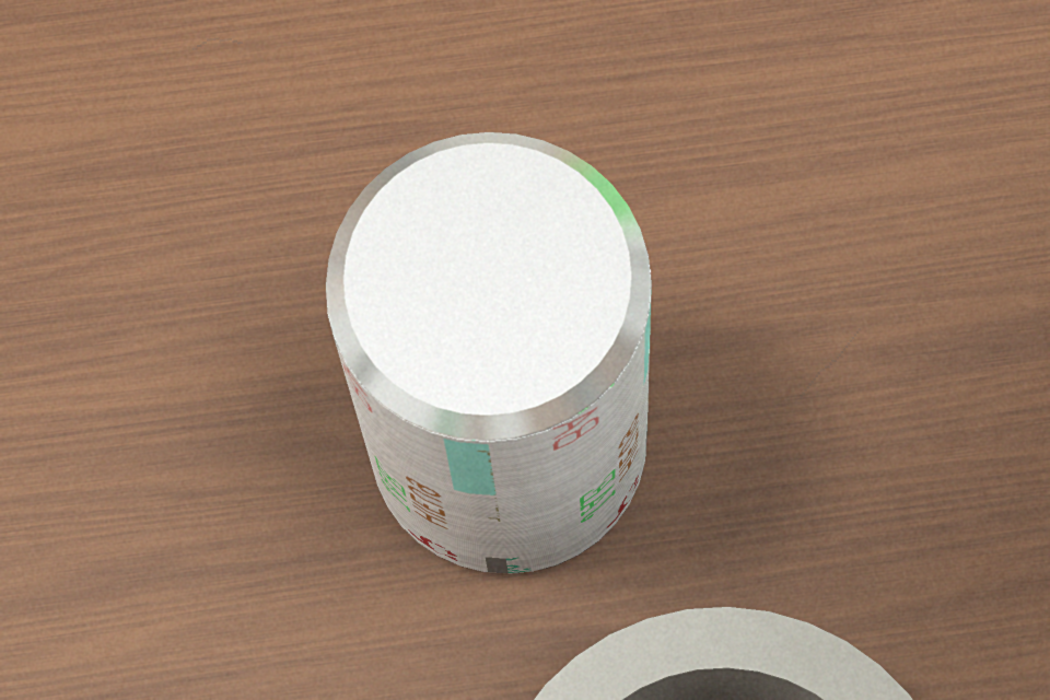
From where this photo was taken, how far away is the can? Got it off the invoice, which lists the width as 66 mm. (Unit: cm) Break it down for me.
True size = 6.6 cm (your figure)
Edges: (351, 396), (650, 308)
Size in the image = sqrt((650 - 351)^2 + (396 - 308)^2) = 312 px
Focal length: about 3000 px
Distance = focal length * true size / size in the image = 3000 * 6.6 / 312 = 63.5 cm
